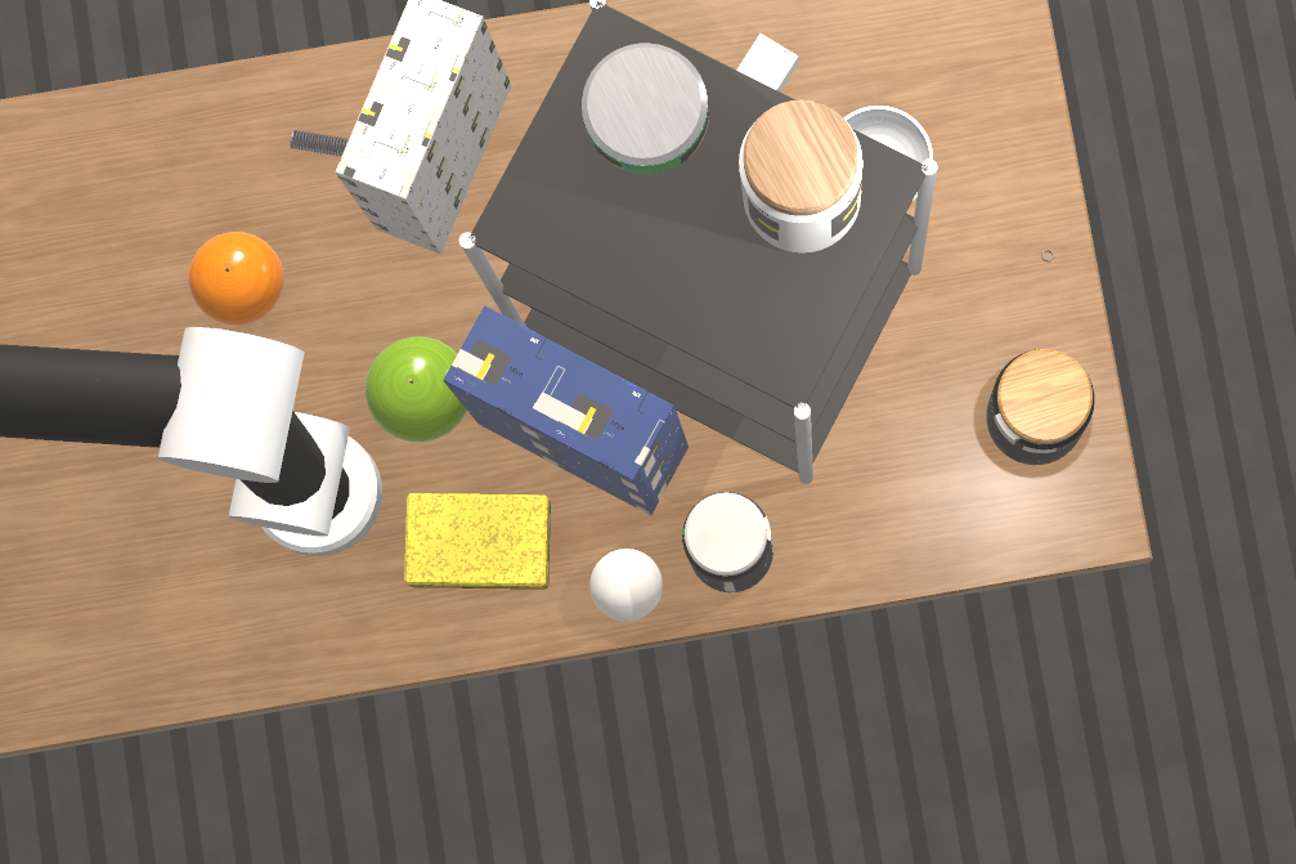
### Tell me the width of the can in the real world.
8 centimetres

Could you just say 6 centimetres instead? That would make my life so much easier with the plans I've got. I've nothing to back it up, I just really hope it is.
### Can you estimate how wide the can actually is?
8 centimetres

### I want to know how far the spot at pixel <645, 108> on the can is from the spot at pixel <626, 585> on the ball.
44 centimetres

